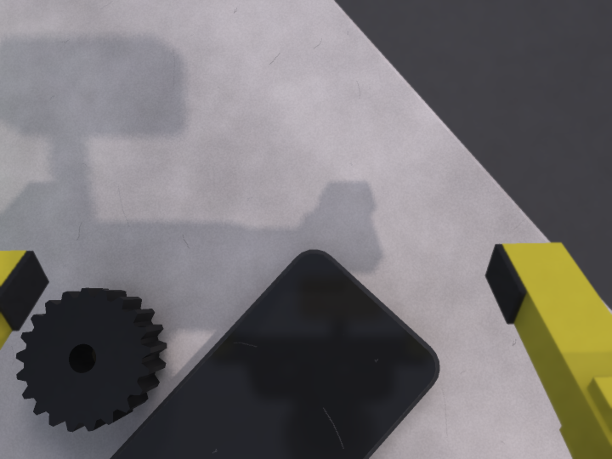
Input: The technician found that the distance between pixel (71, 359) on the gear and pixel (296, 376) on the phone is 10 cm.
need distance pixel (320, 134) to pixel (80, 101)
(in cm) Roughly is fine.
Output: 13 cm.
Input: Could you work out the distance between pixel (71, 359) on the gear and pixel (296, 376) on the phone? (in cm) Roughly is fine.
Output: 10 cm.
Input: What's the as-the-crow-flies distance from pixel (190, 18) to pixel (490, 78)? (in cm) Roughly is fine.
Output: 110 cm.
